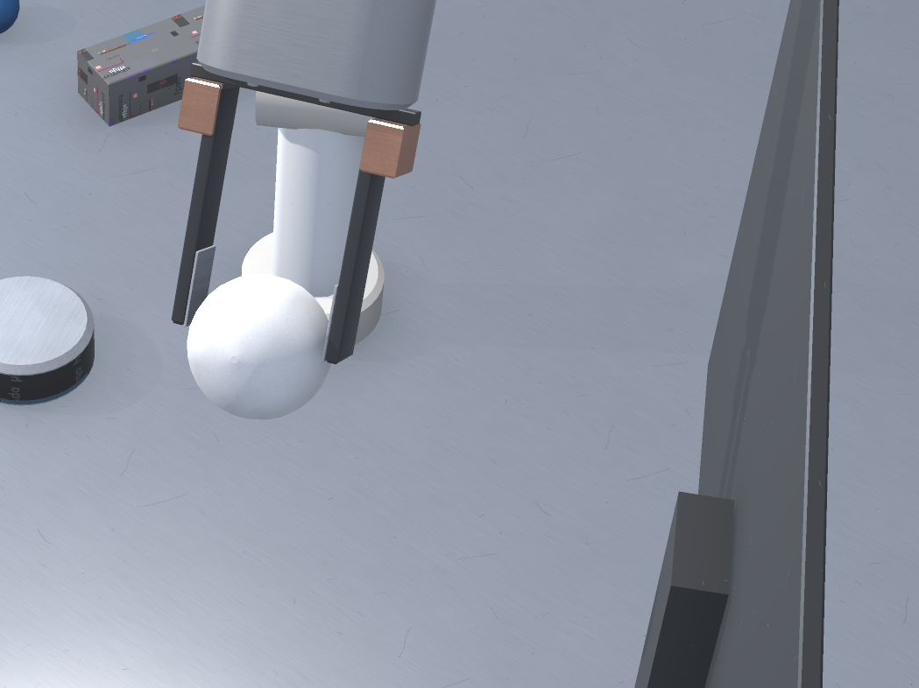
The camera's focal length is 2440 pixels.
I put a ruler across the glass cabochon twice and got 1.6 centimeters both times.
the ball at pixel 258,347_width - 6.2 centimeters
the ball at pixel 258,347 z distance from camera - 108.2 centimeters
